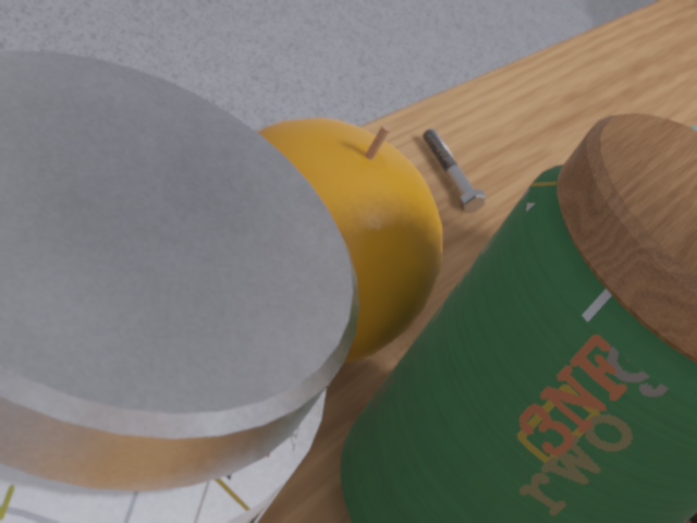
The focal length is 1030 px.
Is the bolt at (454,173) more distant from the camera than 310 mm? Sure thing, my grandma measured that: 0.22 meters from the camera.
no
